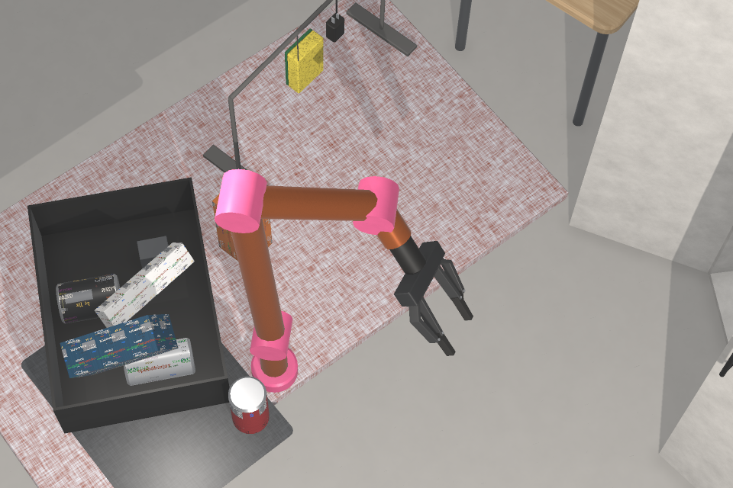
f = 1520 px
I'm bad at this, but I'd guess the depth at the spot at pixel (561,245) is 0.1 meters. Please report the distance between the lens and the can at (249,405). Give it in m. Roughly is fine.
The depth is 2.6 meters.
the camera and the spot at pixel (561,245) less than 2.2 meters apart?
nope
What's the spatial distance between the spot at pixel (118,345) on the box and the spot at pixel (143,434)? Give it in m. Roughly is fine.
I'd say 0.2 meters.
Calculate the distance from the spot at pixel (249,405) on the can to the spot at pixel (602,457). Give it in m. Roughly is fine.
1.3 meters
